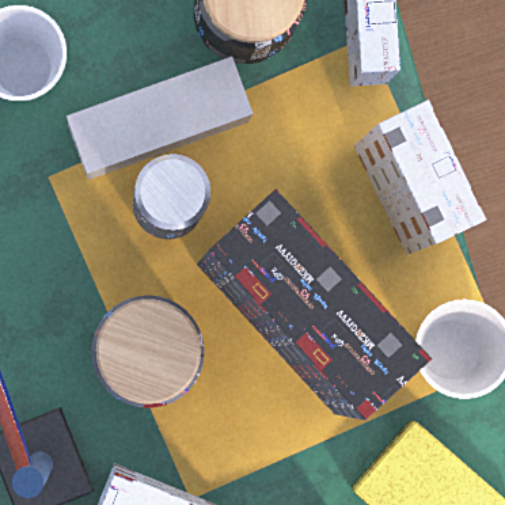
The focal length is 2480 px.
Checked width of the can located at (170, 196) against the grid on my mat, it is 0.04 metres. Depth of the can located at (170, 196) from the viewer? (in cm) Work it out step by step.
Real size = 4.0 cm (from the question)
Endpoints: (133, 196), (209, 196)
Size in the image = 209 − 133 = 76 px
Depth = focal length × real size ÷ size in the image = 2480 × 4.0 ÷ 76 = 130.5 cm
